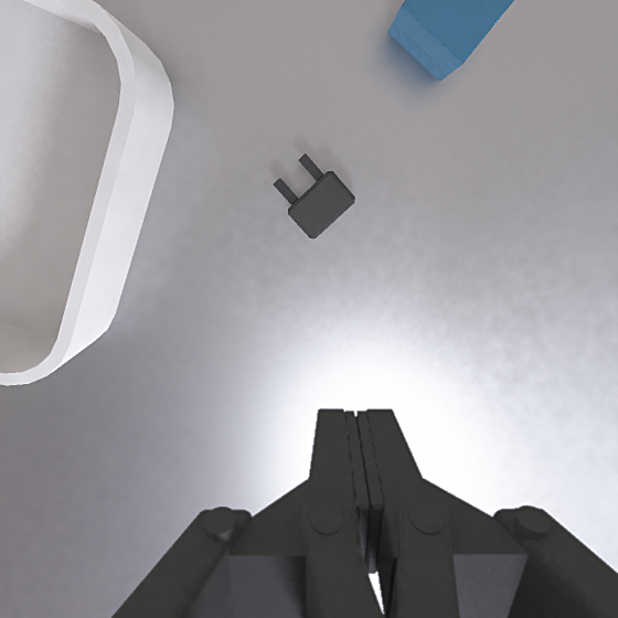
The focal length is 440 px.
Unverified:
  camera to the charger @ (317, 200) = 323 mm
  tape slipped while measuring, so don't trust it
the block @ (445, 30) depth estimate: 230 mm
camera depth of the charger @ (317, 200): 281 mm
